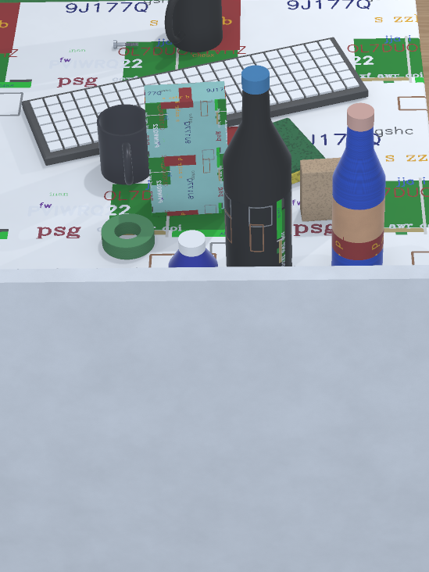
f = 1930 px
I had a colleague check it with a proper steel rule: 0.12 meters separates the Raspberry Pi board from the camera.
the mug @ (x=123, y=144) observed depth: 2.35 meters
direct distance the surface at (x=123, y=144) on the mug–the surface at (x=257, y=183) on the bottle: 0.3 meters
